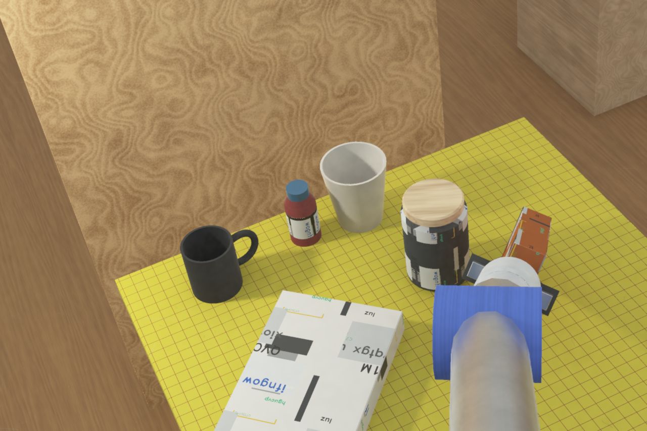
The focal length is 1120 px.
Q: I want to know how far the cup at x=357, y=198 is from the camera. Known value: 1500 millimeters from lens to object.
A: Depth: 1500 millimeters.
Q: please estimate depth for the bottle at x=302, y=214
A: 1510 millimeters from the camera.
